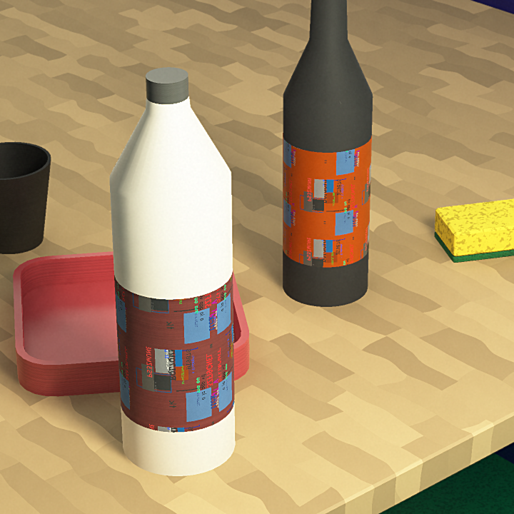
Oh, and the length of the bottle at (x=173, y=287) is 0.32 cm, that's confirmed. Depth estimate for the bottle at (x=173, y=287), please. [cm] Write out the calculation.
0.32 cm can't be right, so I'll go by the picture.
Actual size ≈ 31.7 cm
Opposite edges: (167, 67), (176, 475)
Apparent size = √((176 - 167)² + (475 - 67)²) = 408 px
Focal length ≈ 1770 px
Depth = focal length × actual size / apparent size = 1770 × 31.7 / 408 = 137.5 cm
